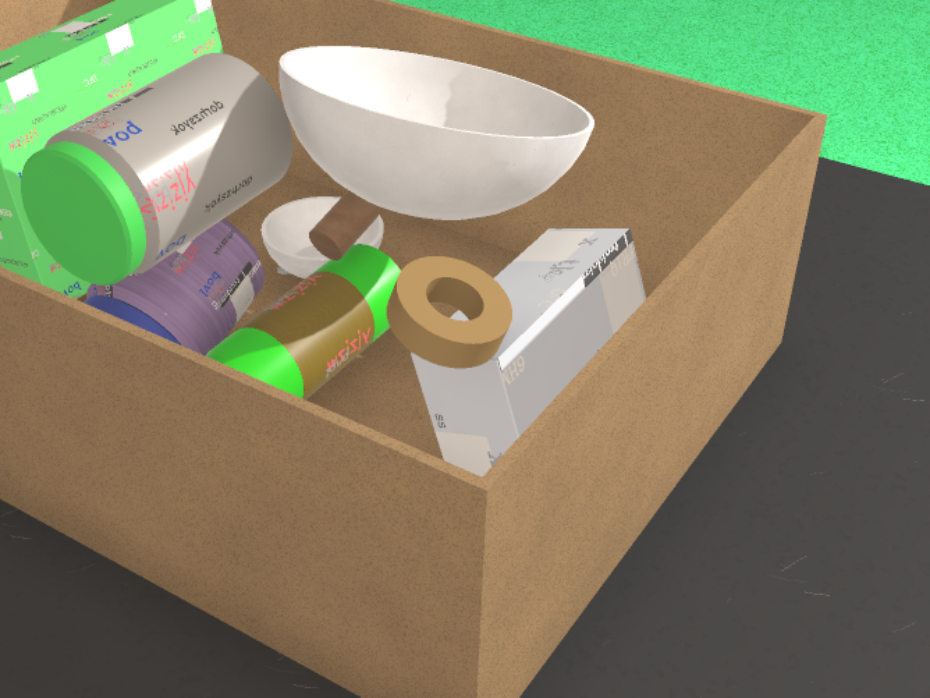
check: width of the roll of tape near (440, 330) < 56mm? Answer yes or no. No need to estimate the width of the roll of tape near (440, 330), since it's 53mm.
yes
